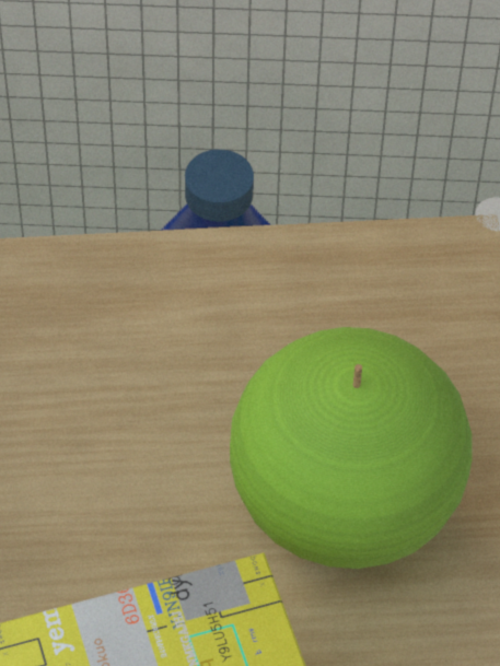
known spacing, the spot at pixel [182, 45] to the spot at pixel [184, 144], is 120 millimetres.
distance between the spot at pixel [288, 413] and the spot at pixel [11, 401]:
160 millimetres.
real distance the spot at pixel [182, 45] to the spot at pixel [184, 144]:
120 millimetres.
